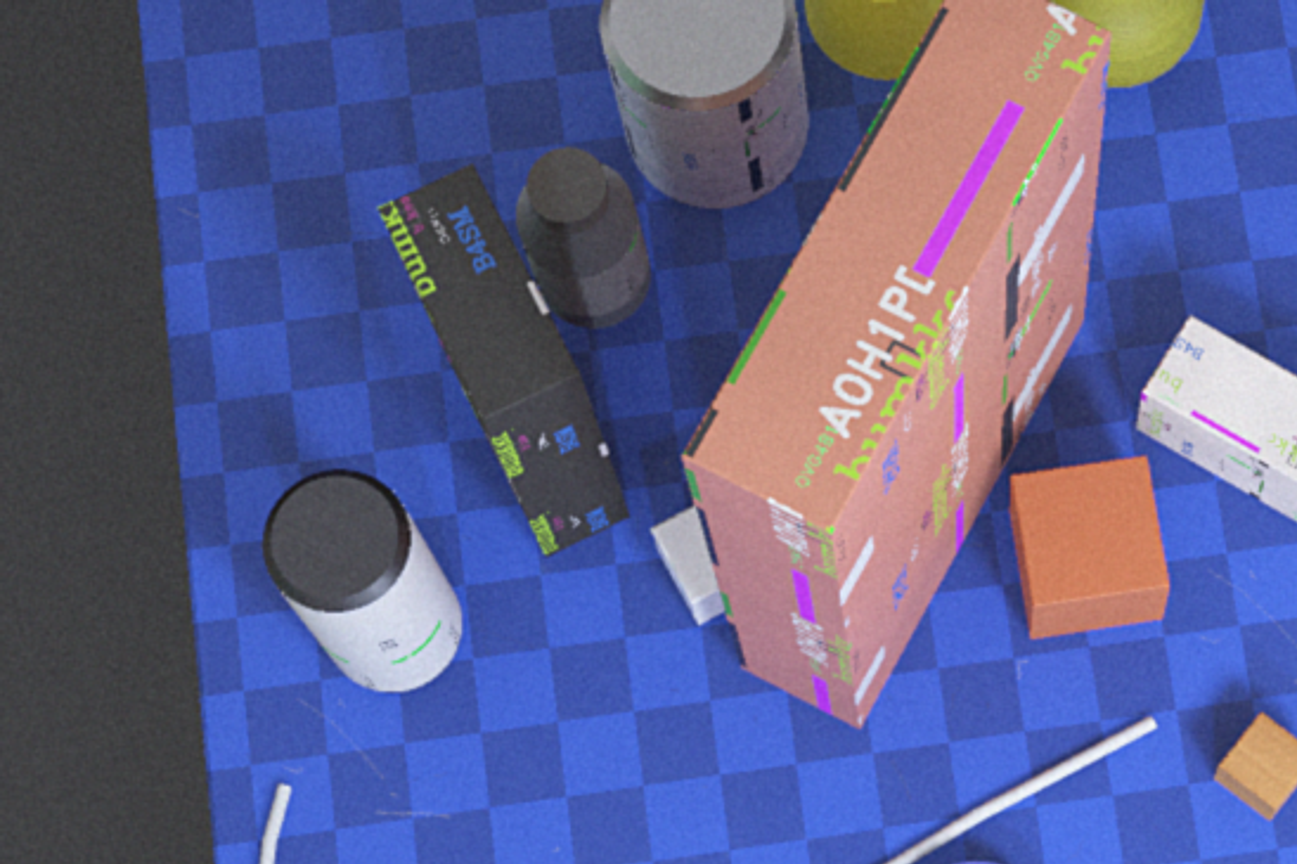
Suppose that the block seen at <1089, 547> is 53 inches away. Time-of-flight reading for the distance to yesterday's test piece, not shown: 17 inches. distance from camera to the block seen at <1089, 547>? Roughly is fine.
53 inches
